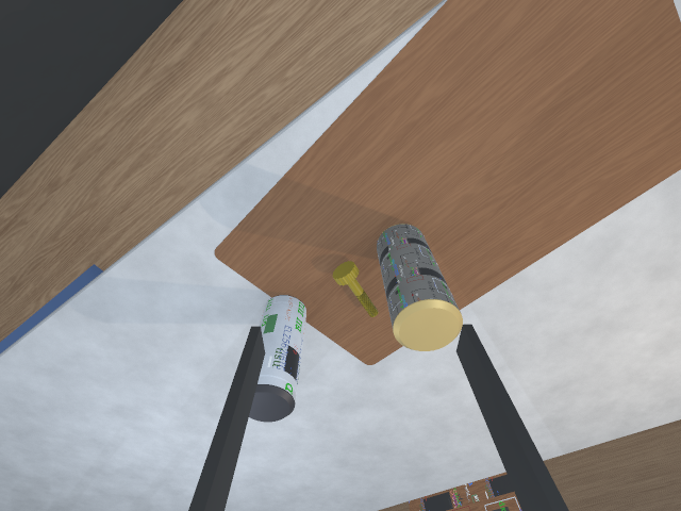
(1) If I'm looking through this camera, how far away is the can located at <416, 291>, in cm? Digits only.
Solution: 24
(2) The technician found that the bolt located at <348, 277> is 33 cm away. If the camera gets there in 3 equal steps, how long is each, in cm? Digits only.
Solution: 11
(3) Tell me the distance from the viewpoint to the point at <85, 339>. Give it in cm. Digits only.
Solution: 41
